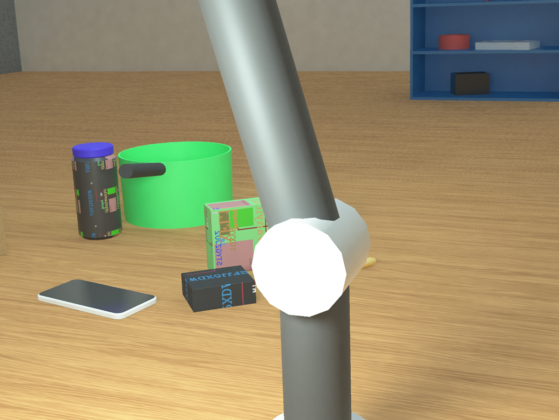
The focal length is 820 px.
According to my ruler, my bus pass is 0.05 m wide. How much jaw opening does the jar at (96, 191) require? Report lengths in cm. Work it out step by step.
Depth ≈ 133.5 cm
Edge pixels: (74, 193), (118, 189)
Size in pixels = √((118 − 74)² + (193 − 189)²) = 44 px
Physical size = depth × size in pixels ÷ focal length = 133.5 × 44 ÷ 820 = 7.2 cm
